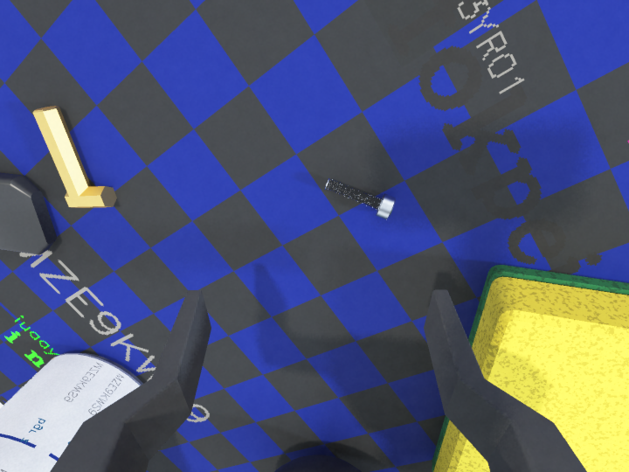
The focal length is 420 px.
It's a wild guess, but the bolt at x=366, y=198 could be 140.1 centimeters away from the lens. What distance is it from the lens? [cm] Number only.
13.1

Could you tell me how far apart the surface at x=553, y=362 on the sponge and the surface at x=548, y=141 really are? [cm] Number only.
6.3

